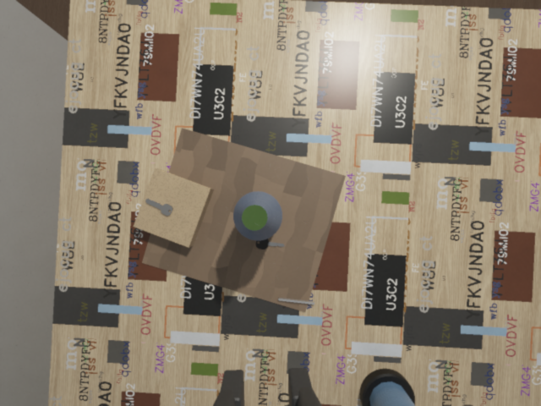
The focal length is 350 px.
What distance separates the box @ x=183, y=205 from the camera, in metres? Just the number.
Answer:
0.585
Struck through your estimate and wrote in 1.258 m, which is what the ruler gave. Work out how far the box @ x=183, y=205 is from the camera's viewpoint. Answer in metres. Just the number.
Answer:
1.258
